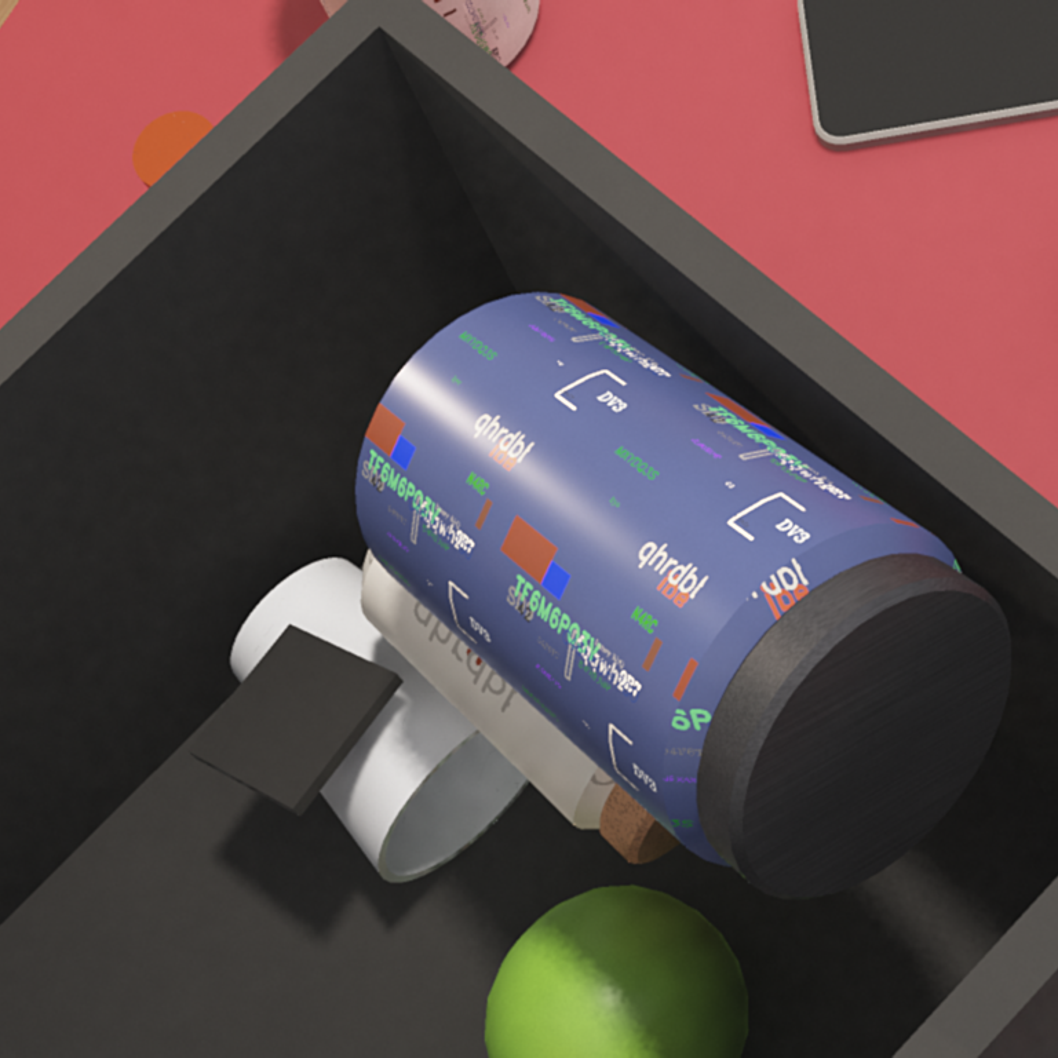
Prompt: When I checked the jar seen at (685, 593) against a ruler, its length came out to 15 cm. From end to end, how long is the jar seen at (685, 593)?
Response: 15 cm.

